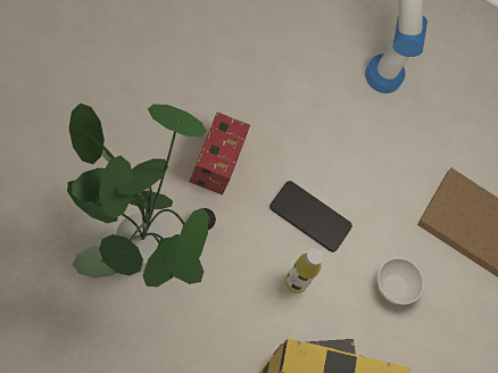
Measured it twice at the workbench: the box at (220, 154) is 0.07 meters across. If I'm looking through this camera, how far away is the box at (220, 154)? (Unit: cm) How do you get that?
True size ≈ 7.0 cm (from the question)
Edges: (202, 146), (237, 160)
Apparent size = sqrt((237 - 202)^2 + (160 - 146)^2) = 38 px
Focal length ≈ 1120 px
Distance = focal length * true size / apparent size = 1120 * 7.0 / 38 = 206.3 cm
